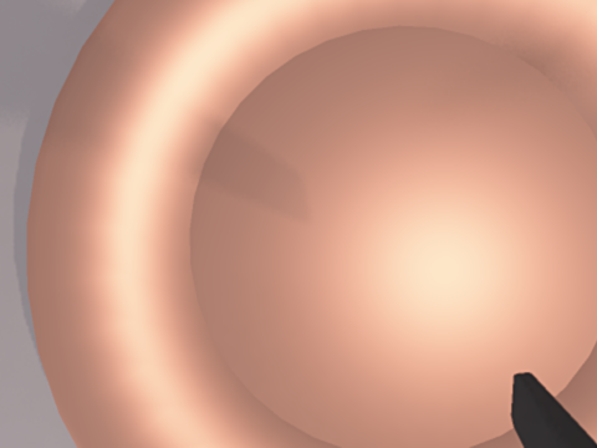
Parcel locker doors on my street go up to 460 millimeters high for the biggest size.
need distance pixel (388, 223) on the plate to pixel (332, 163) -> 22 millimeters
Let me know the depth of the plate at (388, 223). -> 169 millimeters
